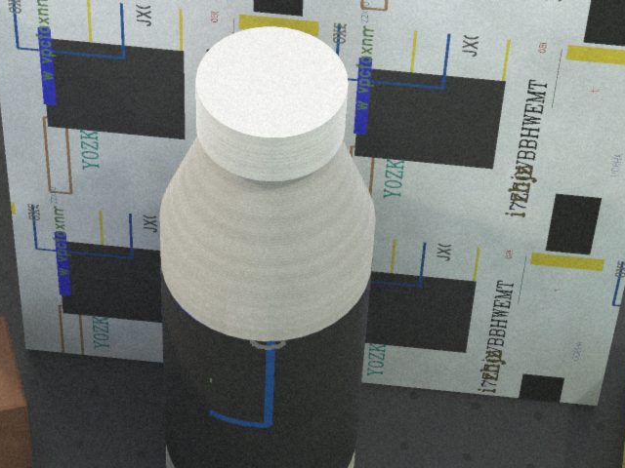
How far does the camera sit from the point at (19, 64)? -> It's roughly 0.493 metres from the lens.
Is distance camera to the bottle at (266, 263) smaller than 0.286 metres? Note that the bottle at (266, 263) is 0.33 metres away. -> No
